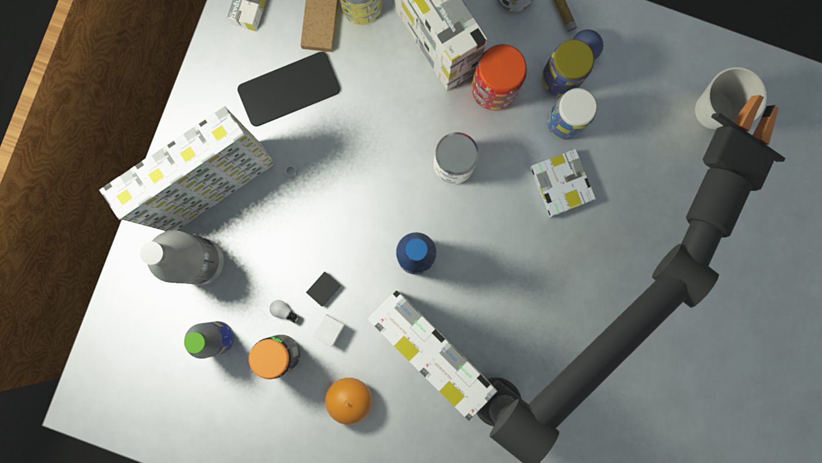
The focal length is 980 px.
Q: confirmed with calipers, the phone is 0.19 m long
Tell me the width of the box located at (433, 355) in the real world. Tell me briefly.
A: 0.07 m wide.
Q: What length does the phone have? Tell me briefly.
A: 0.19 m end to end.
